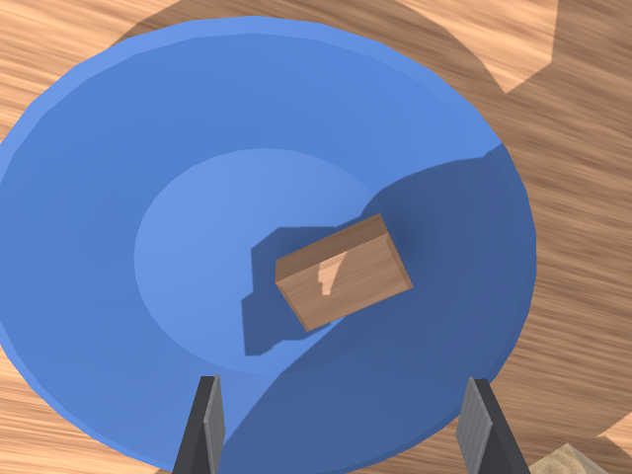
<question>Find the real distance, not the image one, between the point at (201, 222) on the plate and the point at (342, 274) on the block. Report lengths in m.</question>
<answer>0.042 meters</answer>
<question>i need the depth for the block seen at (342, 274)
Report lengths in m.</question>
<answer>0.117 meters</answer>
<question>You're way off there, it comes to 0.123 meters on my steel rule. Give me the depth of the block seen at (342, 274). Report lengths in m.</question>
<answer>0.123 meters</answer>
